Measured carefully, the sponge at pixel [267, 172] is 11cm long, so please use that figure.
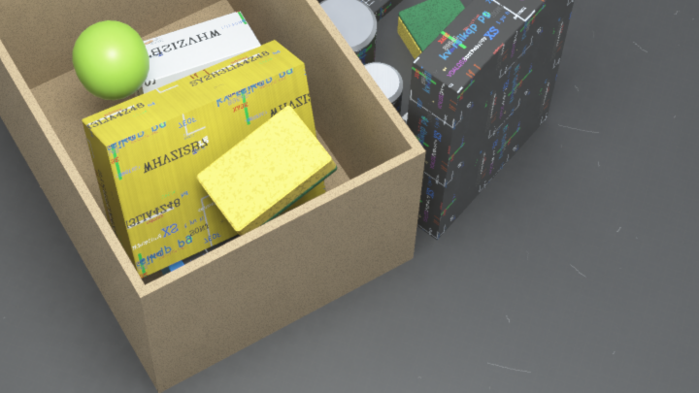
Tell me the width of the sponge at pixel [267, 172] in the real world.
Approximately 7cm

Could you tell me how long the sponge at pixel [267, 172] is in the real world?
11cm

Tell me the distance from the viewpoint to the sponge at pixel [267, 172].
Approximately 154cm

